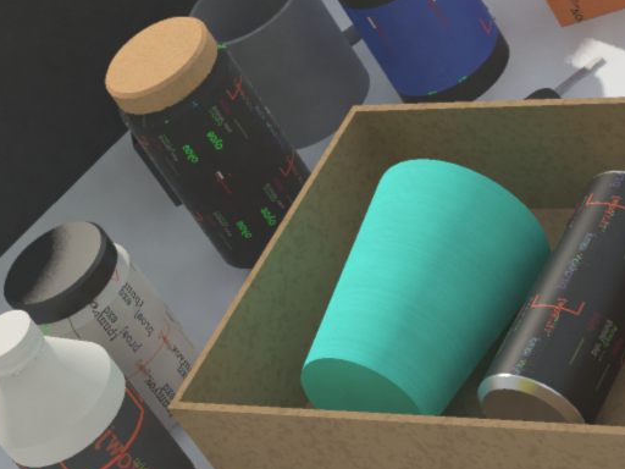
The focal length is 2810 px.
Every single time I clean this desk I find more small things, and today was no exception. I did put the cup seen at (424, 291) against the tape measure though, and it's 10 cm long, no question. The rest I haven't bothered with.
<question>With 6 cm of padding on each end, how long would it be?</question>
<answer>22 cm</answer>
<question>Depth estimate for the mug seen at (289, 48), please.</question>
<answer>126 cm</answer>
